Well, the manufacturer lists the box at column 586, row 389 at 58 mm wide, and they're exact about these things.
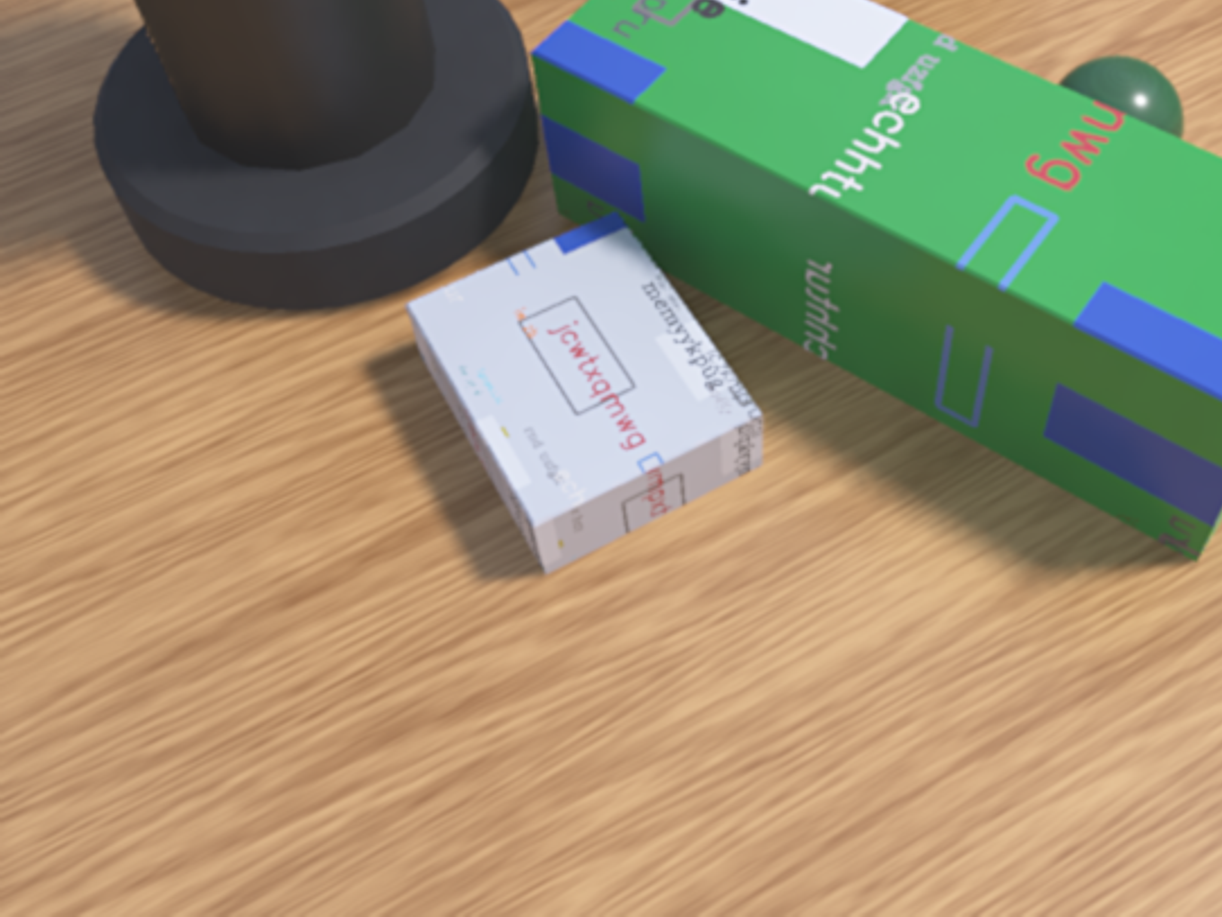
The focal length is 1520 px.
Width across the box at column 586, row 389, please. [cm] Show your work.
Real size = 5.8 cm, as given
Answer: 5.8 cm
